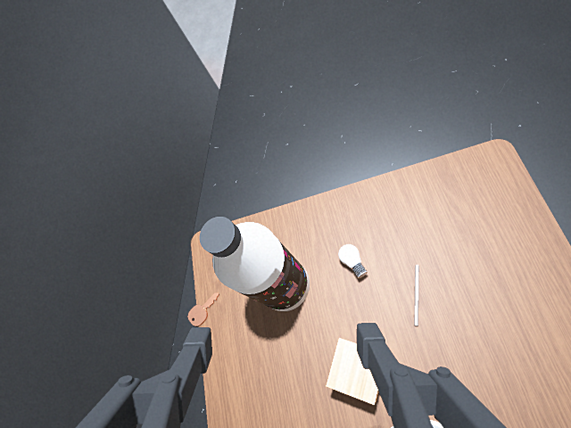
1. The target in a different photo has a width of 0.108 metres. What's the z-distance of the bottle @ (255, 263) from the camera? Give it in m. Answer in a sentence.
Its depth is about 0.313 metres.
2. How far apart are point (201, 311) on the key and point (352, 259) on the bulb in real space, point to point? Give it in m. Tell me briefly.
0.205 metres
